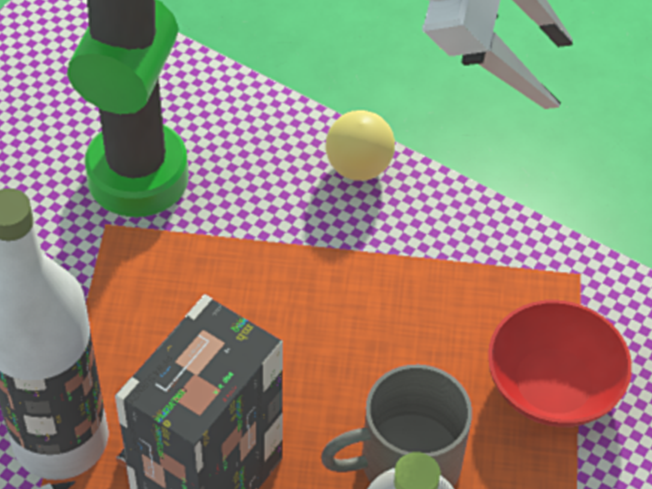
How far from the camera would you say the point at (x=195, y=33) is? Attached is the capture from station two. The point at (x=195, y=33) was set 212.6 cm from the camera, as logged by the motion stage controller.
212.6 cm.
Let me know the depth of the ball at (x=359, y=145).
About 105.6 cm.
